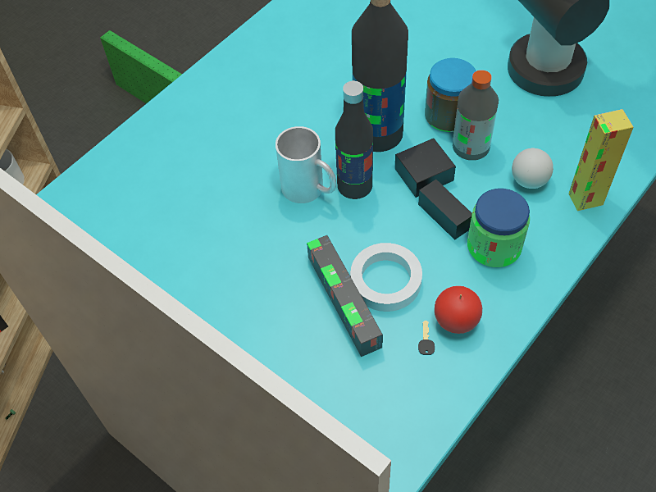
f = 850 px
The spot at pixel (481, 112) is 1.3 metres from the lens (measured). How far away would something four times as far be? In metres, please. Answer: 5.2 metres
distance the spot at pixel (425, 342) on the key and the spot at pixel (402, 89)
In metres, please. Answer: 0.4 metres
